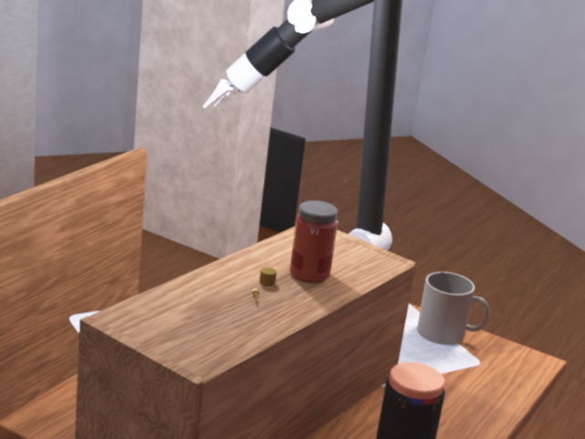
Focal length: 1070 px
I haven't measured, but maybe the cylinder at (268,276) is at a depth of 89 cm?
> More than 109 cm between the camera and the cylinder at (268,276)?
yes
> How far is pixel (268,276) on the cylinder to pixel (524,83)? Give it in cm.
344 cm
